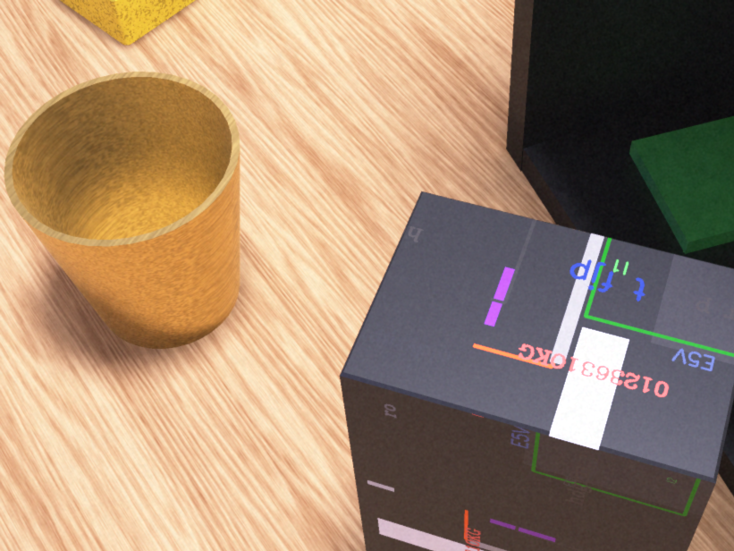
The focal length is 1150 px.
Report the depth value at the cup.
I'd say 50 cm.
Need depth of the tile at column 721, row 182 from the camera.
Somewhere near 51 cm.
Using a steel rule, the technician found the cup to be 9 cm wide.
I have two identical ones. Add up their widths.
That would be 18 cm.
